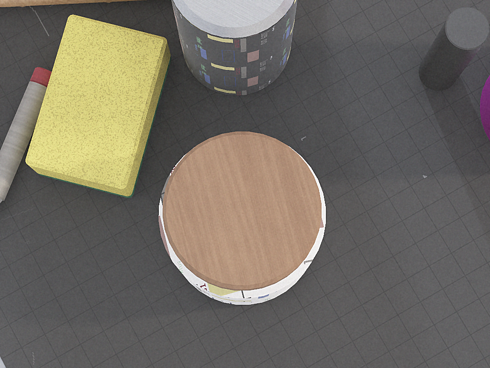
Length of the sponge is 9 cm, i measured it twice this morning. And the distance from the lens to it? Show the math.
Actual size ≈ 9.0 cm, as given
Endpoints: (77, 184), (121, 27)
Size in the image = √((121 − 77)² + (184 − 27)²) = 163 px
Focal length ≈ 1020 px
Distance = focal length × actual size ÷ size in the image = 1020 × 9.0 ÷ 163 = 56.3 cm
